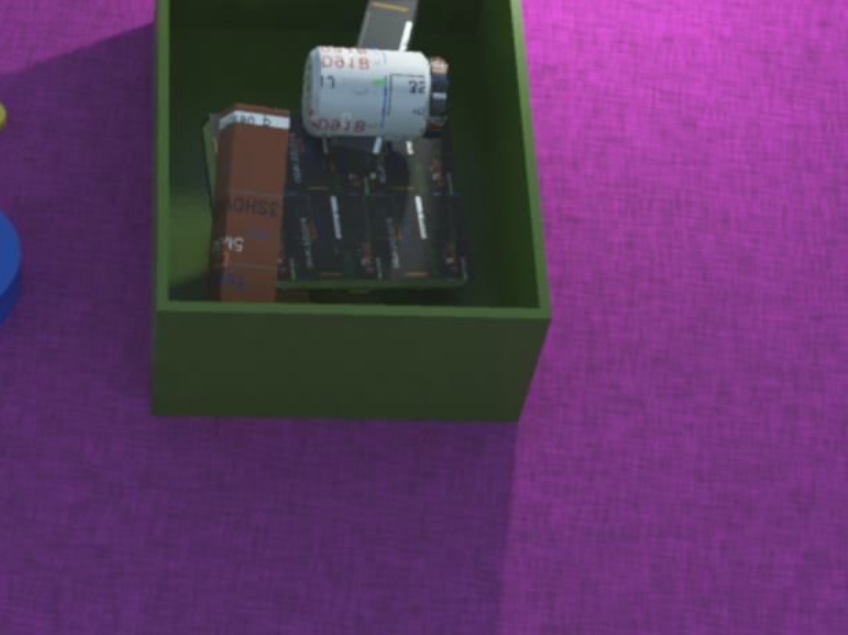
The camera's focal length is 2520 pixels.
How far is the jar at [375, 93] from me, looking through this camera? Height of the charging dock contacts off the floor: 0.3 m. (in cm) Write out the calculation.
Physical span ≈ 11.8 cm
Endpoints: (303, 90), (448, 99)
Apparent span = √((448 - 303)² + (99 - 90)²) = 145 px
Distance = focal length × physical span / apparent span = 2520 × 11.8 / 145 = 205.1 cm
